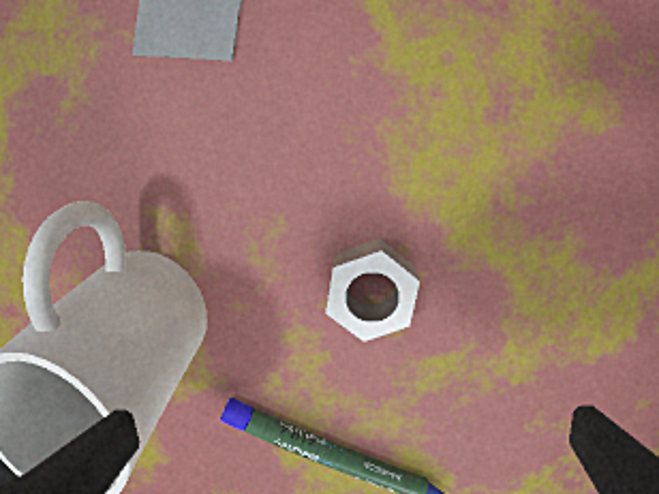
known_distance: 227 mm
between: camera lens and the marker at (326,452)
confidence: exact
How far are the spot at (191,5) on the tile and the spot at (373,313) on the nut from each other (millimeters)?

I get 145 mm.

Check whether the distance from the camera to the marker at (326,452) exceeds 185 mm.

Yes

